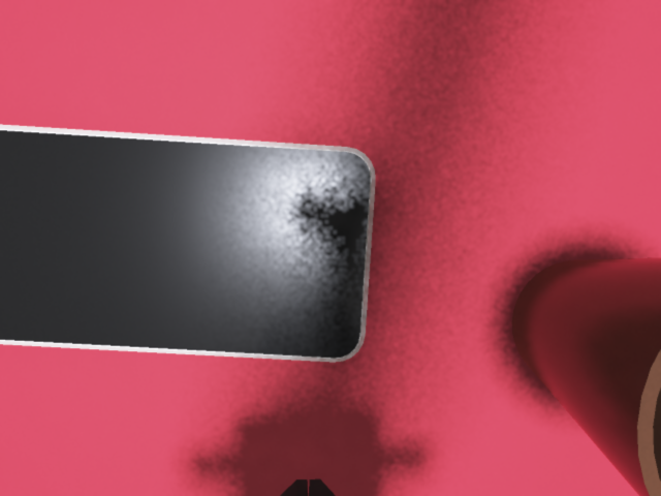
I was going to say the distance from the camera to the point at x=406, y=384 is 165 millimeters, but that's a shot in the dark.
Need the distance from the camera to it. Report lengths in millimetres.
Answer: 188 millimeters.
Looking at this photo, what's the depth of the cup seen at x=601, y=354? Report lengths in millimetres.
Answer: 116 millimeters.
